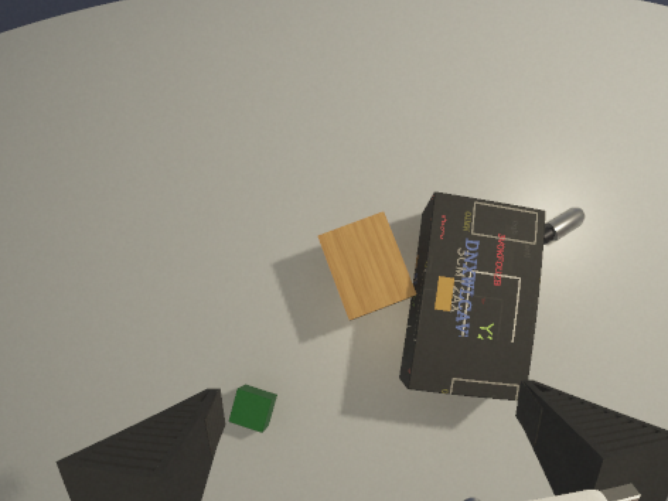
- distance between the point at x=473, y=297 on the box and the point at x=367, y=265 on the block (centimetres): 8.4
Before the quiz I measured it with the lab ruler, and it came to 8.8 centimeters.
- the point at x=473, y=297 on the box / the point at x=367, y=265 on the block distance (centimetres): 8.8
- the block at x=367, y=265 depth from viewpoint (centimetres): 37.3
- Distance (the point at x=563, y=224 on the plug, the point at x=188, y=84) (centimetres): 41.4
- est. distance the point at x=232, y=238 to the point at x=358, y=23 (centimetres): 27.1
